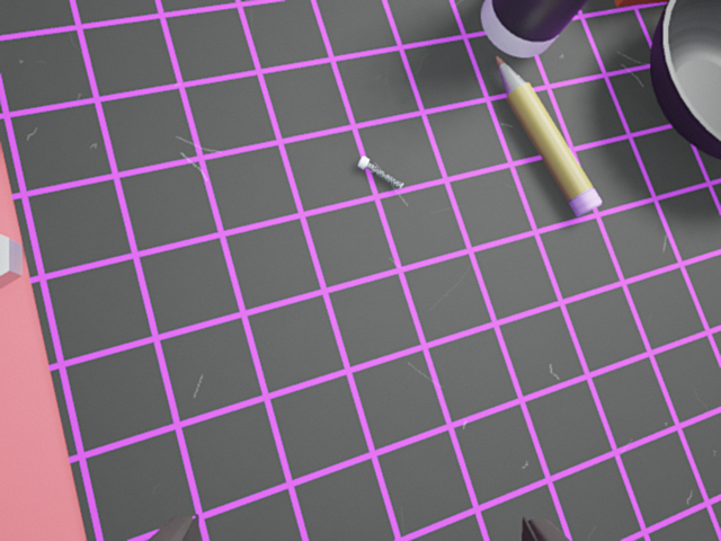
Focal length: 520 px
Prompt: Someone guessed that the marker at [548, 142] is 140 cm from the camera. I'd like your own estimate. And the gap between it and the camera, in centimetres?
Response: 29.4 cm

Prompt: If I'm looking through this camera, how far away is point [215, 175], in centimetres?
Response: 26.8 cm

